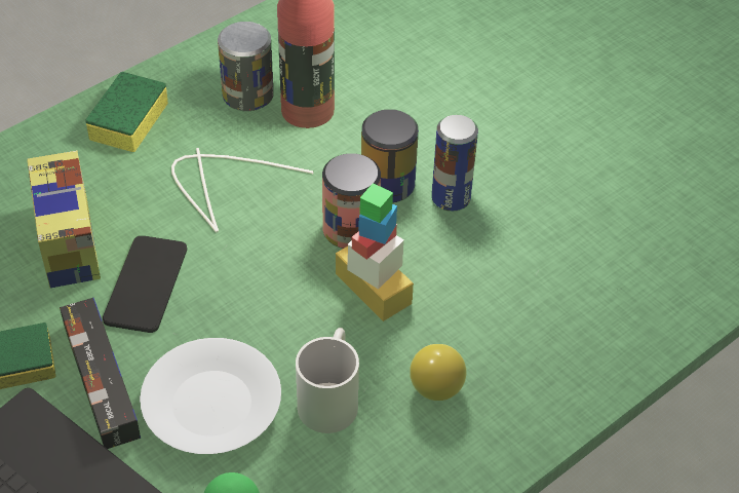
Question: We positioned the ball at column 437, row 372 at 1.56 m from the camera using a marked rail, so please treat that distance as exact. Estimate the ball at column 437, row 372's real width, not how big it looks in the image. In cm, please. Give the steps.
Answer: Distance = 156.0 cm (as stated)
Edges: (418, 352), (457, 391)
Apparent span = √((457 − 418)² + (391 − 352)²) = 55 px
Focal length ≈ 1340 px
Actual span = distance × apparent span / focal length = 156.0 × 55 / 1340 = 6.4 cm
